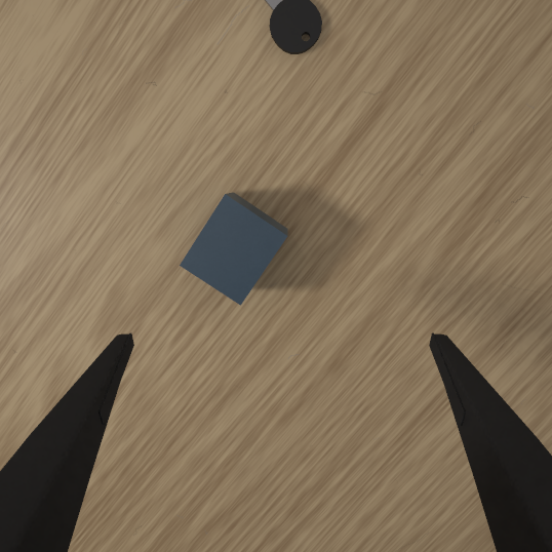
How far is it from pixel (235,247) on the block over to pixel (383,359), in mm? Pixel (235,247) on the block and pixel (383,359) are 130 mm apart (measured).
130
